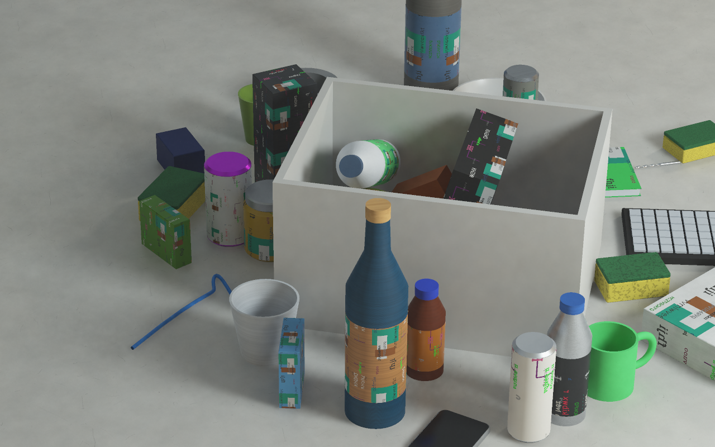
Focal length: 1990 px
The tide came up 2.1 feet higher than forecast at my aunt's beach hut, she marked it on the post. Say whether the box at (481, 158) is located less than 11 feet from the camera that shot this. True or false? true
